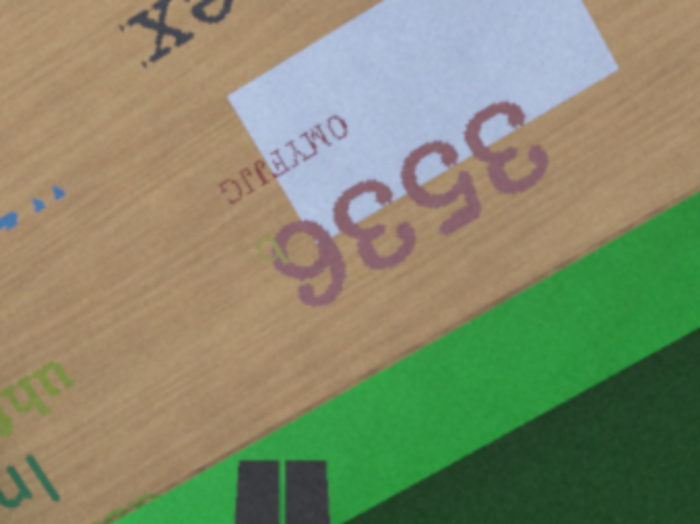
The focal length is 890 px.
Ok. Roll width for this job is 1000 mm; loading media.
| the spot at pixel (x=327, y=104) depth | 188 mm |
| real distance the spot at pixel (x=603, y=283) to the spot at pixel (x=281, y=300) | 722 mm |
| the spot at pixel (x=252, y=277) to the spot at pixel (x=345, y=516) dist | 752 mm |
